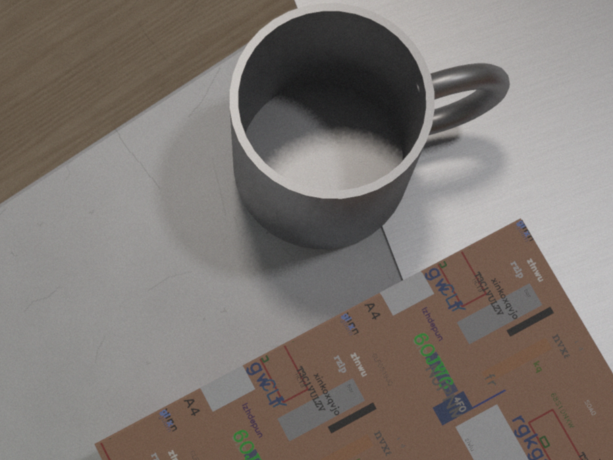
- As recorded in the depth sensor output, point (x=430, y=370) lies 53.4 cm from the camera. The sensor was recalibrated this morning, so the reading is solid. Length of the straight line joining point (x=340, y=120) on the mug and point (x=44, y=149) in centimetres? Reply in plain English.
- It comes to 67.9cm.
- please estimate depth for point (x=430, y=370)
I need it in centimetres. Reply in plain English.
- It's 53.4cm away.
